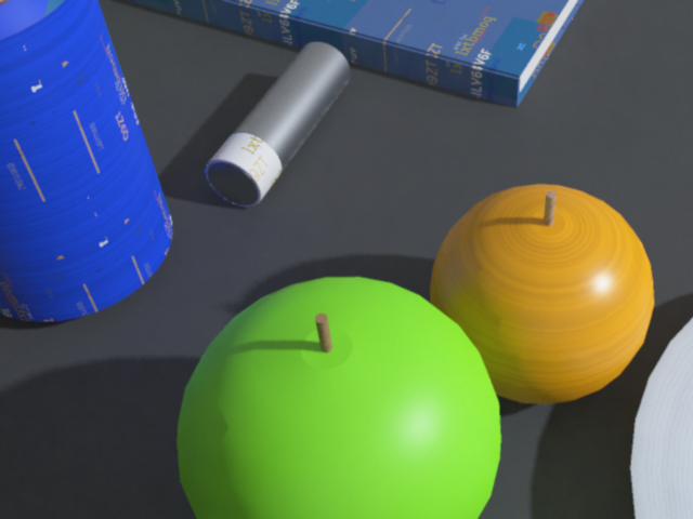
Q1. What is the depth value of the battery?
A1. 12.4 inches

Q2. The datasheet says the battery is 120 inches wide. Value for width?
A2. 120 inches can't be right. It looks like about 0.8 inches.

